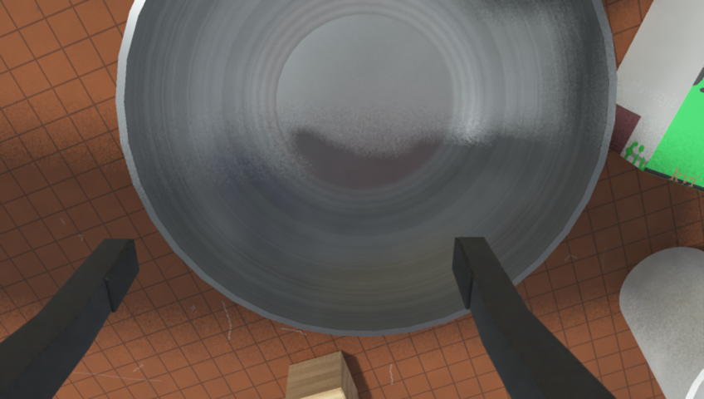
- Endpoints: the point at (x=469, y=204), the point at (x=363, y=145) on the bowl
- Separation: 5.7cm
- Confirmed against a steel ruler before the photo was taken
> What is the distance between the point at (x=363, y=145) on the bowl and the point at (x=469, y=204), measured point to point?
5.7cm
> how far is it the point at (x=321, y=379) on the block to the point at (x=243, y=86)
15.5cm
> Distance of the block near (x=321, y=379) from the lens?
29.3cm
